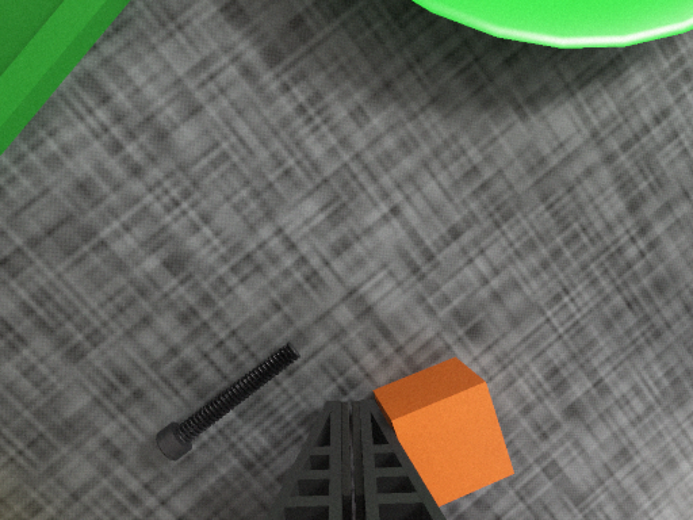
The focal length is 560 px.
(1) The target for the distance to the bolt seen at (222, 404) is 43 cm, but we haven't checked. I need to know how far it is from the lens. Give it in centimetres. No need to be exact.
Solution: Roughly 15 cm.
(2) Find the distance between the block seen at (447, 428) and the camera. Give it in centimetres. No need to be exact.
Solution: Roughly 15 cm.
